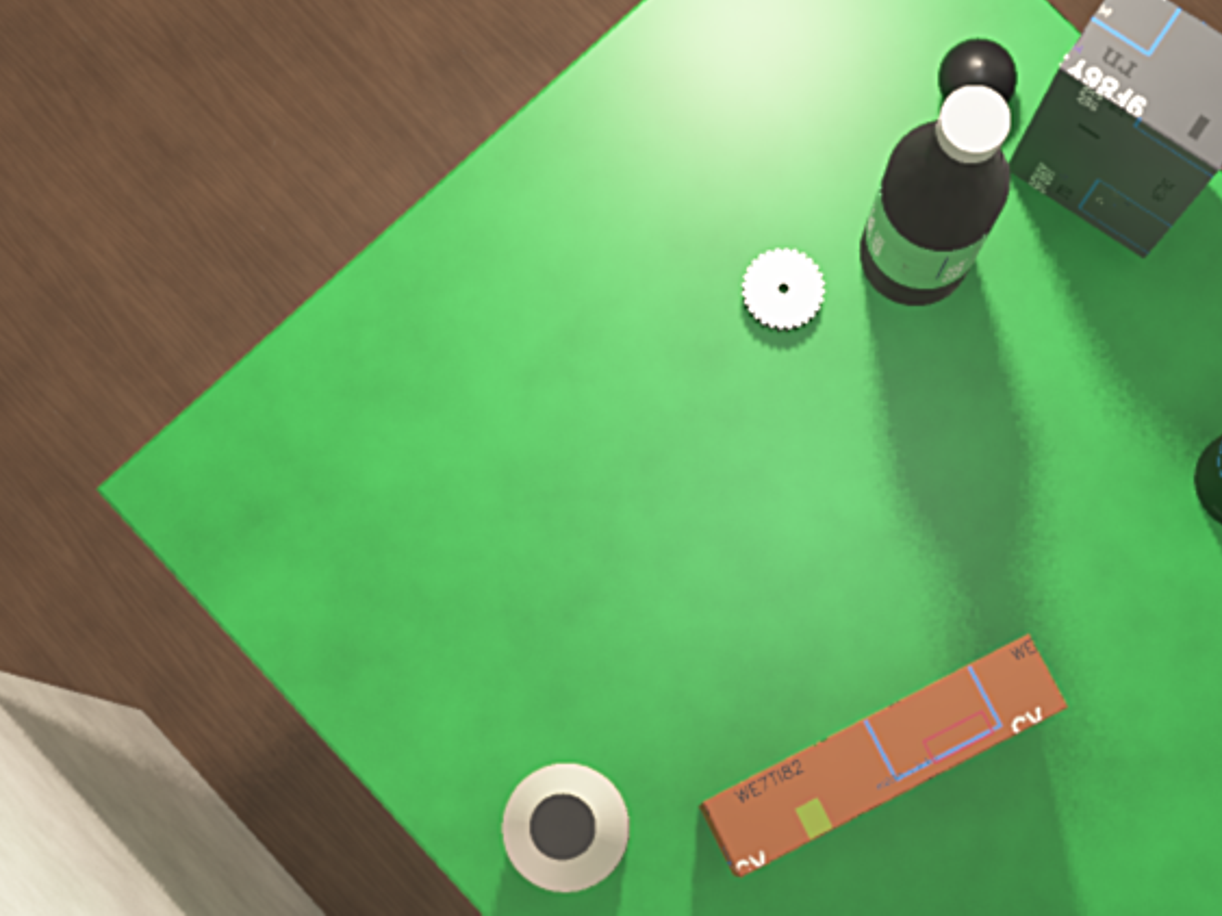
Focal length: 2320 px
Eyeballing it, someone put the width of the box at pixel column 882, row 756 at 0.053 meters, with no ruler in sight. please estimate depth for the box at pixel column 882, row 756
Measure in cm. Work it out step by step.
Real size ≈ 3.9 cm
Opposite edges: (863, 720), (901, 794)
Size in pixels = sqrt((901 - 863)^2 + (794 - 720)^2) = 83 px
Depth = focal length * real size / size in pixels = 2320 * 3.9 / 83 = 109.0 cm
